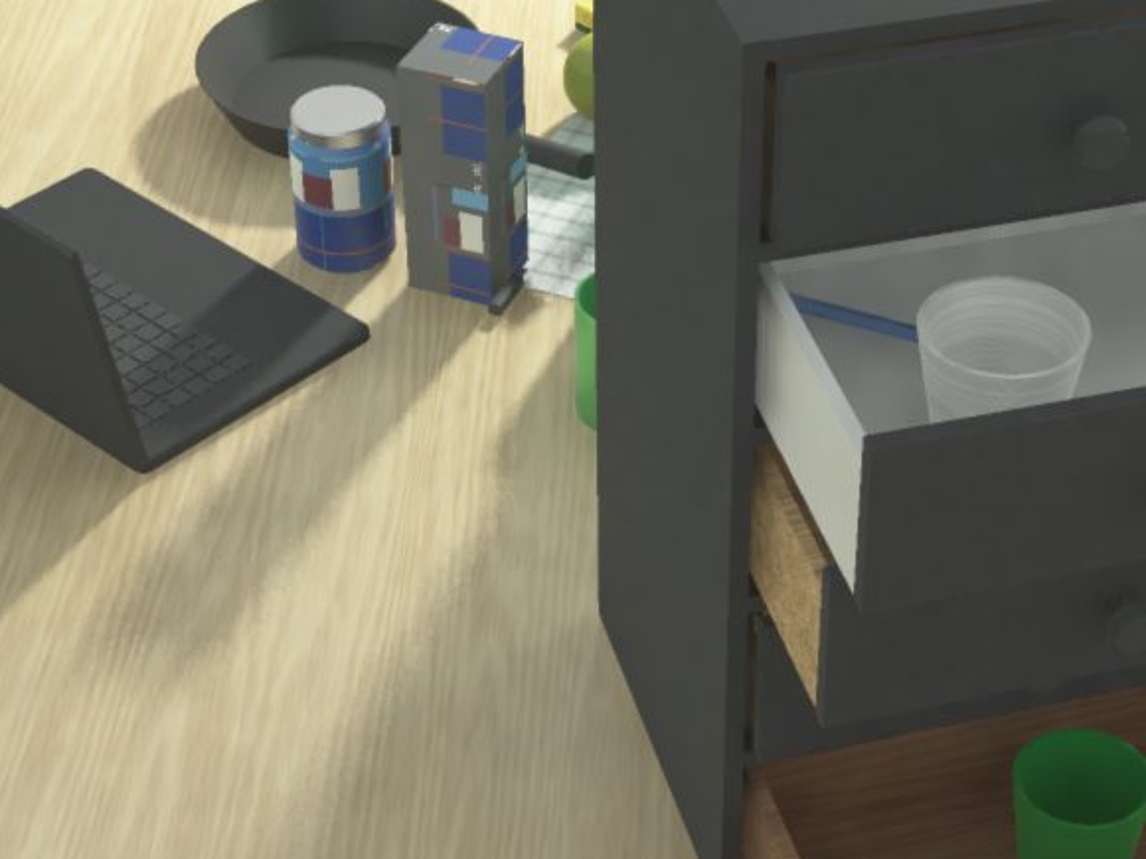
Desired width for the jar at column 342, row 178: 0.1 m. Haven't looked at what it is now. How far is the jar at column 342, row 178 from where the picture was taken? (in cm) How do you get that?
True size ≈ 7.4 cm
Edge pixels: (293, 182), (391, 176)
Size in pixels = √((391 - 293)² + (182 - 176)²) = 98 px
Focal length ≈ 2950 px
Depth = focal length × true size / size in pixels = 2950 × 7.4 / 98 = 222.8 cm
